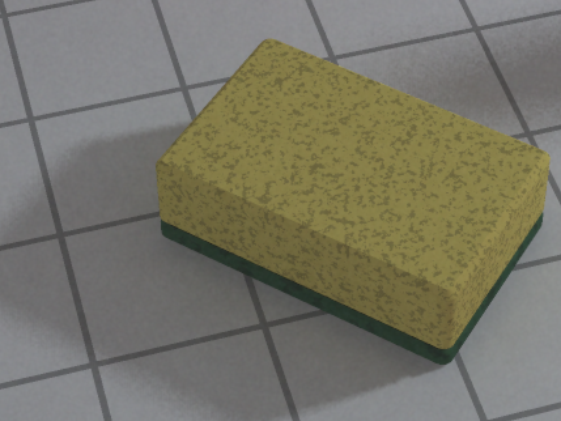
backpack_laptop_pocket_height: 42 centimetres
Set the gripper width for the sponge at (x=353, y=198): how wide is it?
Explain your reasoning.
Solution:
Distance ~ 54.5 cm
Endpoints: (300, 298), (396, 91)
Apparent span = sqrt((396 - 300)**2 + (298 - 91)**2) = 228 px
Focal length ~ 1950 px
Real span = distance * apparent span / focal length = 54.5 * 228 / 1950 = 6.4 cm
